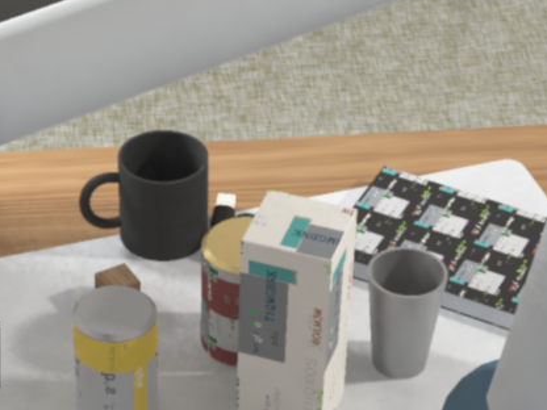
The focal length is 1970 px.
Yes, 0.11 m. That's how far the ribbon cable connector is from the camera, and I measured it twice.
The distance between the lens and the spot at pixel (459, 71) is 3.66 m.
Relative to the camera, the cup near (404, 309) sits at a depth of 1.59 m.
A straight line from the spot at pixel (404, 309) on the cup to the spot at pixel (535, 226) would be 0.24 m long.
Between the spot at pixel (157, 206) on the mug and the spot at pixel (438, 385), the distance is 0.29 m.
